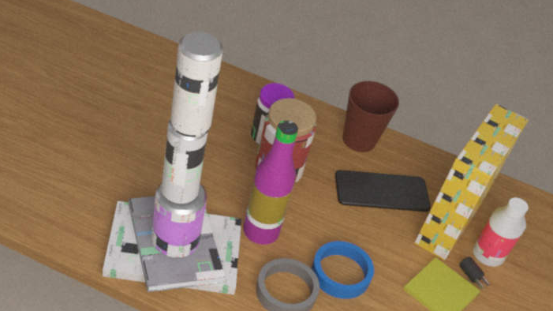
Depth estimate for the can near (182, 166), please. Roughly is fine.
It's about 111cm away.
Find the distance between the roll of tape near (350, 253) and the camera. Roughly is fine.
About 132cm from the camera.
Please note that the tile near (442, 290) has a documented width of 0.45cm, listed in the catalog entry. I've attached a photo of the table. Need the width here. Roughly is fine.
Roughly 9cm. The 0.45cm figure must have the wrong number or unit.
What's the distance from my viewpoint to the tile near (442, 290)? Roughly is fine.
129cm.
